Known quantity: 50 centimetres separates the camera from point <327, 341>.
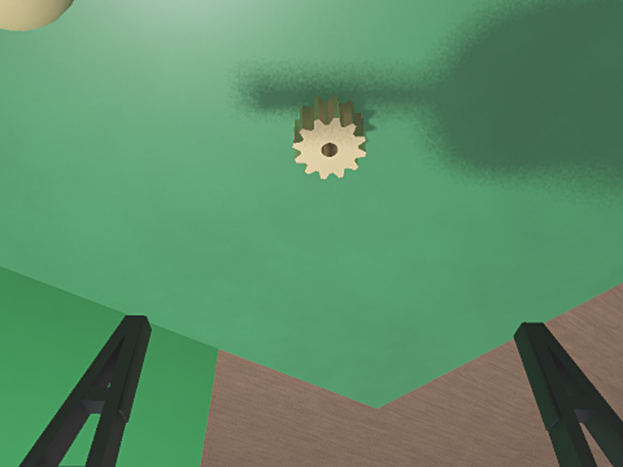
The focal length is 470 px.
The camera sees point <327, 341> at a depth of 50 centimetres.
